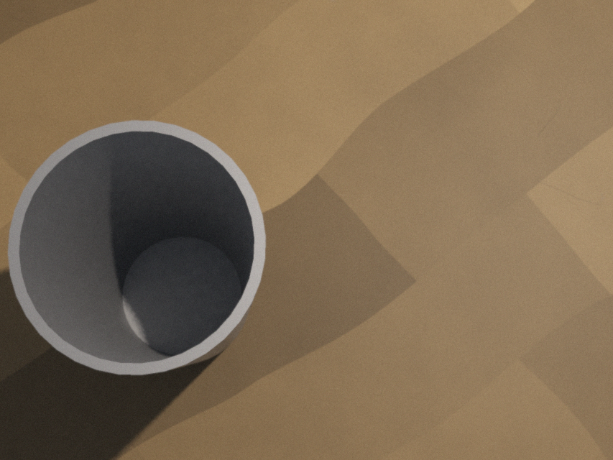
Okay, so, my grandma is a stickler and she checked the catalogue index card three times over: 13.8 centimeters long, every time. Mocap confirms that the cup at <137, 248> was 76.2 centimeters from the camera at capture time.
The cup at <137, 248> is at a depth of 76.2 centimeters.
